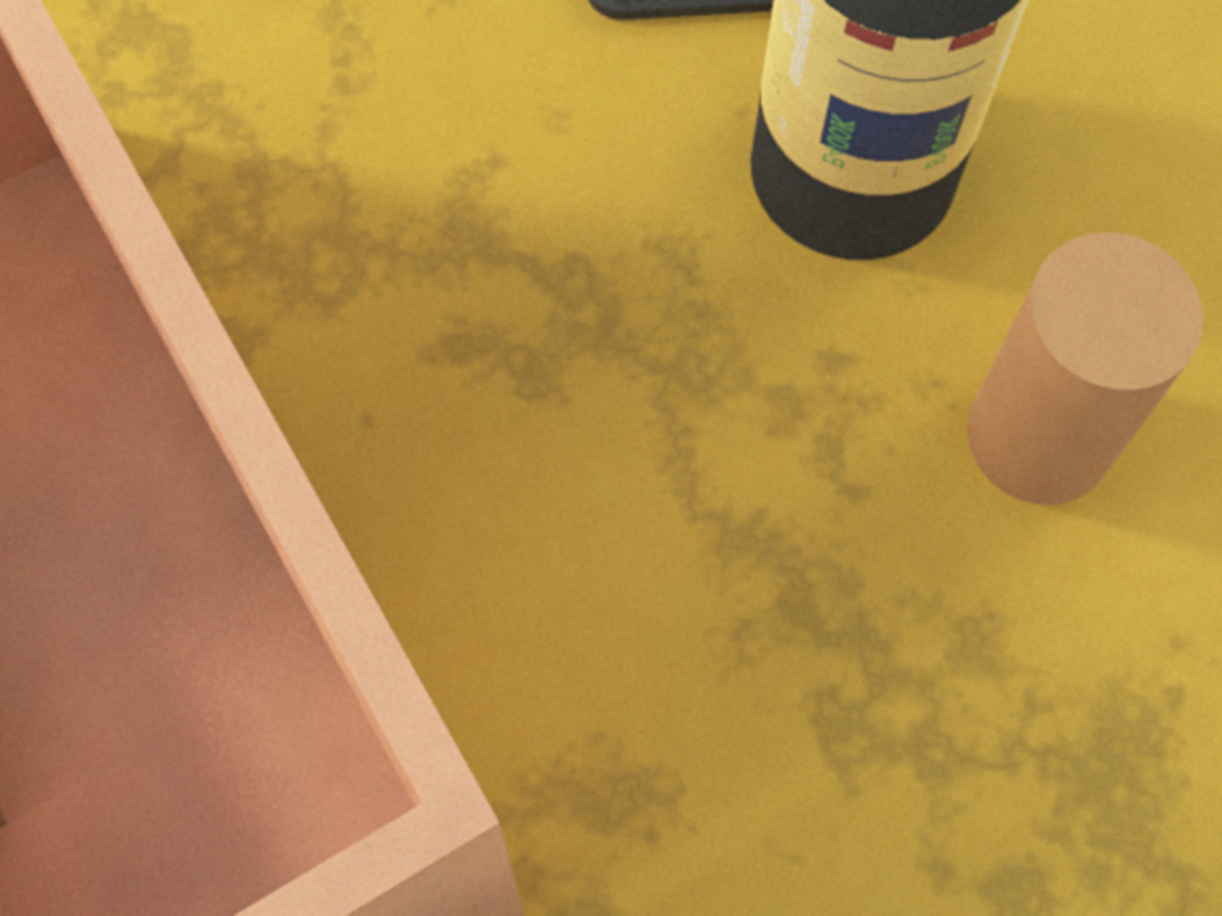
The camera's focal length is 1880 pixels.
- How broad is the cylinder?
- 38 mm or so.
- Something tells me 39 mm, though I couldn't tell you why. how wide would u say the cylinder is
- I'd estimate 38 mm.
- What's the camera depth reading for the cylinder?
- 429 mm from the camera.
